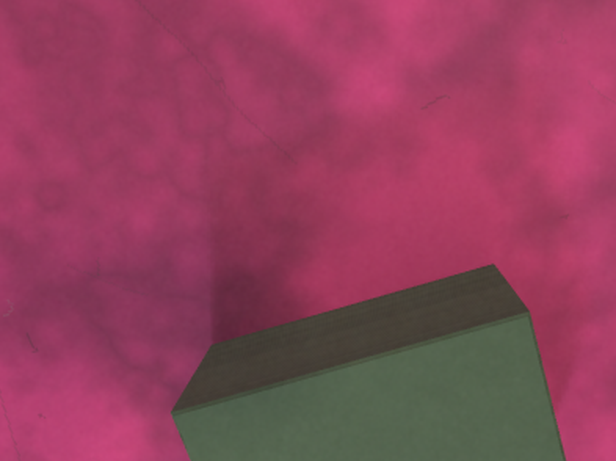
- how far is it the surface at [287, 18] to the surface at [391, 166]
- Approximately 1.5 inches
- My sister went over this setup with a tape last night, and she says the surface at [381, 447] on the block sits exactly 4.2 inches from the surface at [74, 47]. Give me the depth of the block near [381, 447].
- Approximately 4.9 inches
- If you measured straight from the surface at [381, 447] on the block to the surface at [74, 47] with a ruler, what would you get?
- 4.2 inches
